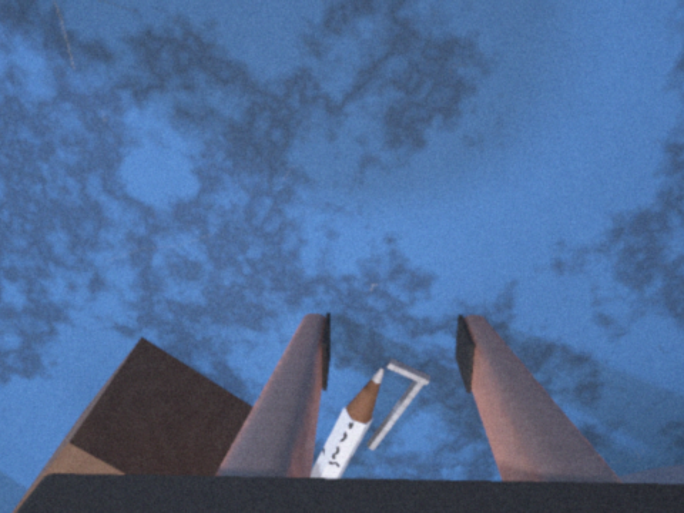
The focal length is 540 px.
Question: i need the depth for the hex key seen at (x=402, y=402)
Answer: Somewhere near 17.5 cm.

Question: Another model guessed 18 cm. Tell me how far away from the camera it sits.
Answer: 17.5 cm, roughly.

